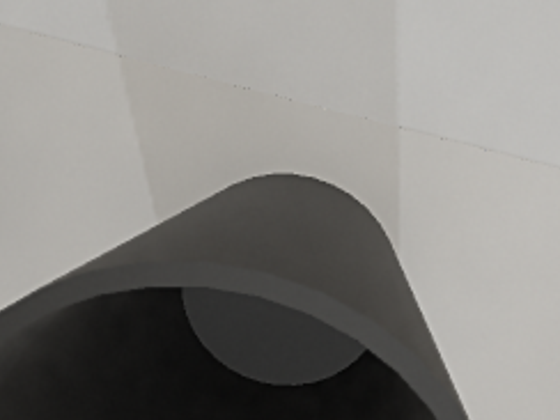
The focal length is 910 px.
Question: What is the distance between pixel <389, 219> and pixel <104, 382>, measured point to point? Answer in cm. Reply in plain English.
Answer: Estimated: 7.5 centimeters.

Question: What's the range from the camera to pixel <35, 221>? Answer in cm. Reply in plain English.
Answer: 22 centimeters from the camera.

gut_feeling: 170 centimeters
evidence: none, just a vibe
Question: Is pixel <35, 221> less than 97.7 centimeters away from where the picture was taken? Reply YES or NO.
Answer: YES

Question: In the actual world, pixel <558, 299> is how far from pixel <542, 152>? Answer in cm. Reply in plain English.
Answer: 3.5 centimeters or so.

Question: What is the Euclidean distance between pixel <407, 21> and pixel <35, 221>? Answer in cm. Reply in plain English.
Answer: The distance is about 9.7 centimeters.

